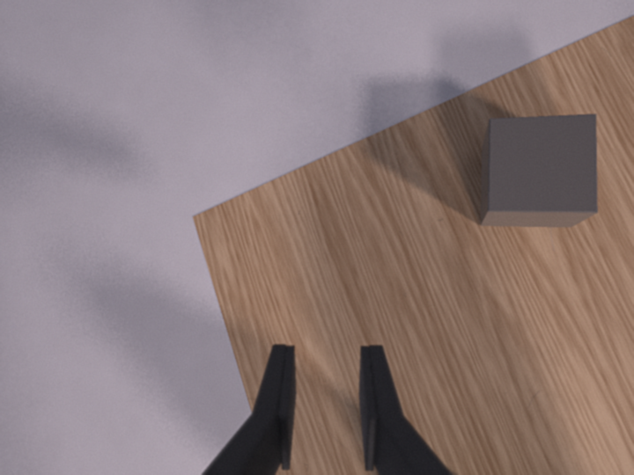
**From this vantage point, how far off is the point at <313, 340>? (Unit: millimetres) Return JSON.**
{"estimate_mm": 223}

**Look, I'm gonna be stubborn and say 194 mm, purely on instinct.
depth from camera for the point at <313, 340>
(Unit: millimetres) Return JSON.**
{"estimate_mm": 223}

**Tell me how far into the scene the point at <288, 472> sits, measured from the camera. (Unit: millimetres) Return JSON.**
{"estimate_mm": 218}

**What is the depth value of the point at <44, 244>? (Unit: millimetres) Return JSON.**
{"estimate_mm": 276}

